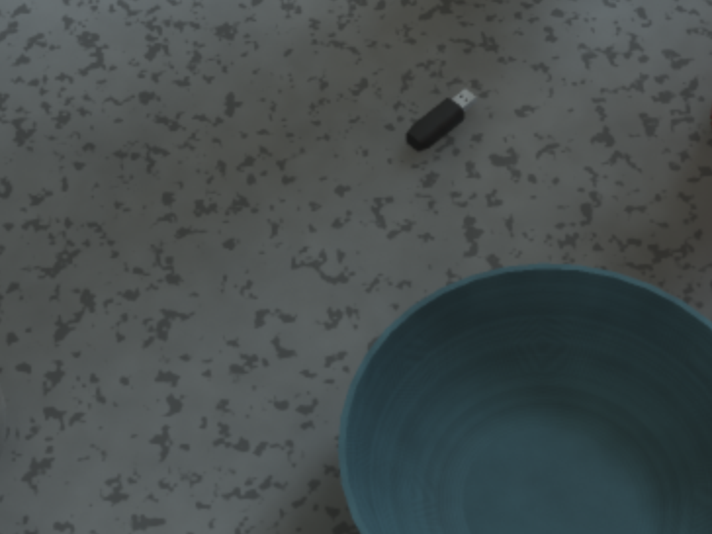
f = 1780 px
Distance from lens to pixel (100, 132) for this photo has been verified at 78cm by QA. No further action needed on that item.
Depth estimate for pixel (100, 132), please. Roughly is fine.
78cm.

